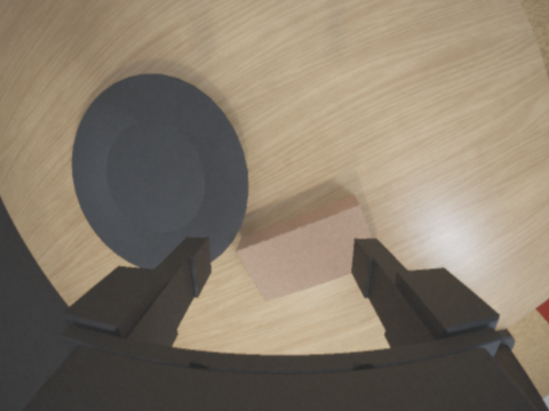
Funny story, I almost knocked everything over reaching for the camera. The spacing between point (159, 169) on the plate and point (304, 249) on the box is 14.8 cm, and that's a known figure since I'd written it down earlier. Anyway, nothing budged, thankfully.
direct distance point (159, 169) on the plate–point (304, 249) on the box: 14.8 cm
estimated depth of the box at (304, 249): 22.6 cm
